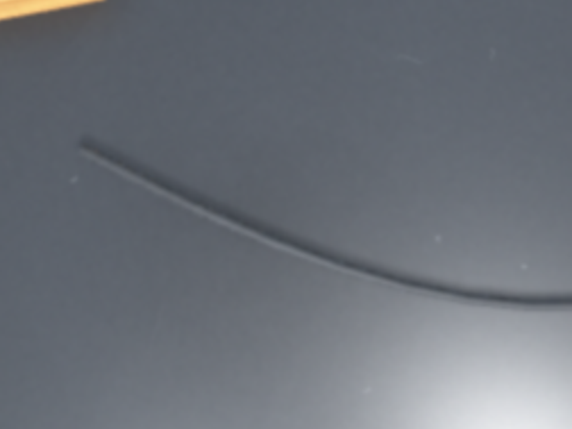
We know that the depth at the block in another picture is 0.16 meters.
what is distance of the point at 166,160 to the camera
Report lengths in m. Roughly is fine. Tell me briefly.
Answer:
Roughly 0.3 meters from the viewpoint.
